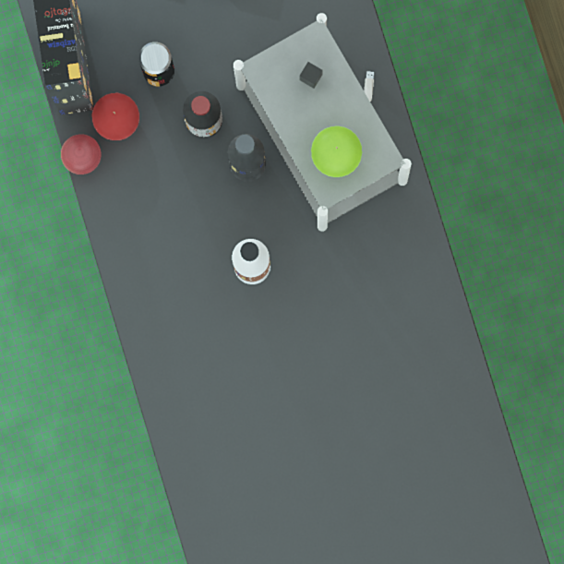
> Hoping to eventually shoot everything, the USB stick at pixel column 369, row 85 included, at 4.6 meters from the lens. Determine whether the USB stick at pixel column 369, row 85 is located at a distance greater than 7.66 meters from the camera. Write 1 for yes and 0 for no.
0
